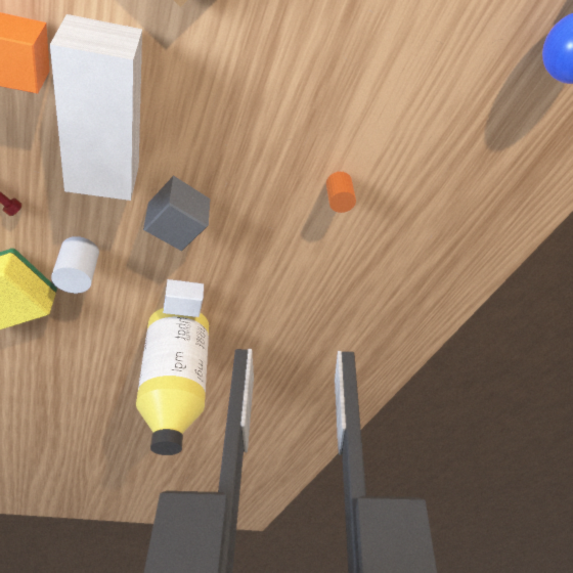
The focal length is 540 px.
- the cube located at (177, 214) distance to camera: 17.3 in
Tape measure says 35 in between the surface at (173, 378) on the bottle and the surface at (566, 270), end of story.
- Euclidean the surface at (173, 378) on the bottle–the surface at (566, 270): 35 in
